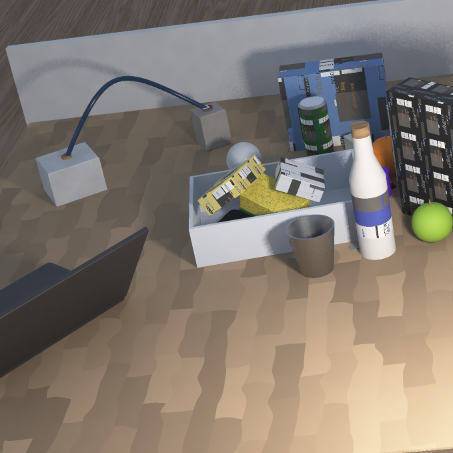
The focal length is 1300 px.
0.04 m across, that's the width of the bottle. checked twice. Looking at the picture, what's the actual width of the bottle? 0.04 m
